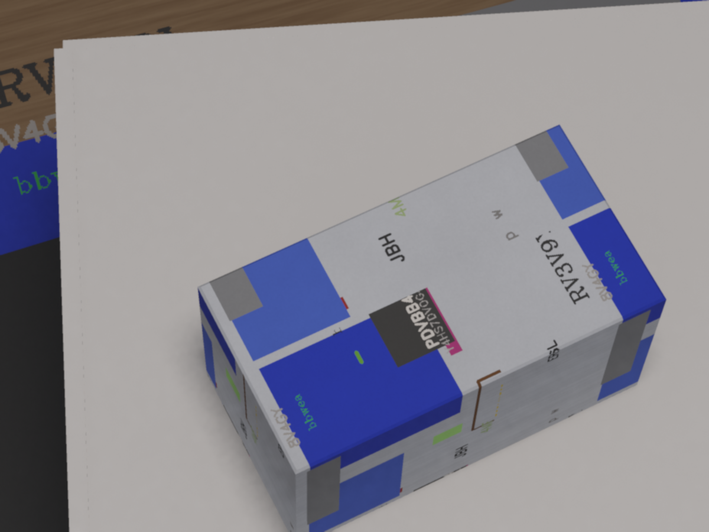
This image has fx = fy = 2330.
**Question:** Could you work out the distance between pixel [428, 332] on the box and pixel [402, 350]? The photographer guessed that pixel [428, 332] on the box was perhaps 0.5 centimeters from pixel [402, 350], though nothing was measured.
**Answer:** Approximately 1 centimeter.

